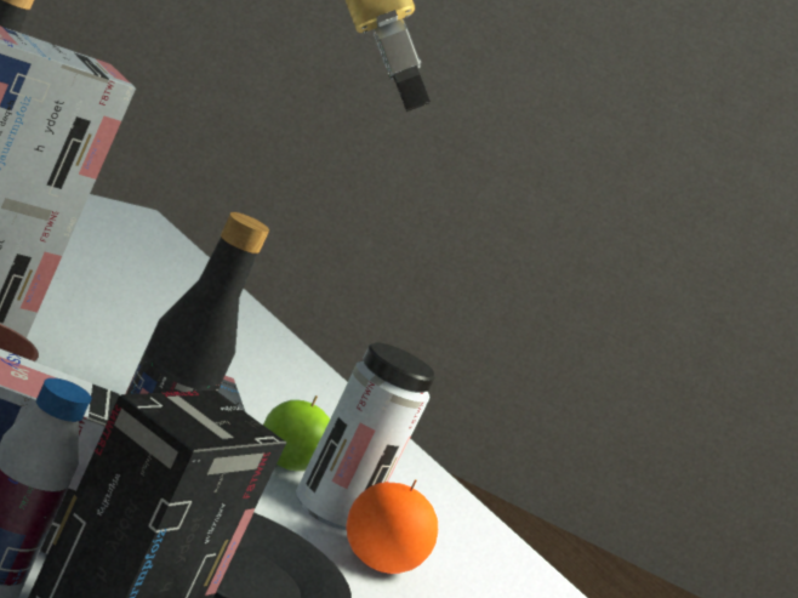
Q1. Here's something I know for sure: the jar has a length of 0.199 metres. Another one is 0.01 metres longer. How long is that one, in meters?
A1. 0.209 metres

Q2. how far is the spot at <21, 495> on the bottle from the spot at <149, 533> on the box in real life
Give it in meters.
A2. 0.118 metres

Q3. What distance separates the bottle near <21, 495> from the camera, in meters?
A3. 1.219 metres

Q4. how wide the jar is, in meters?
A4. 0.082 metres

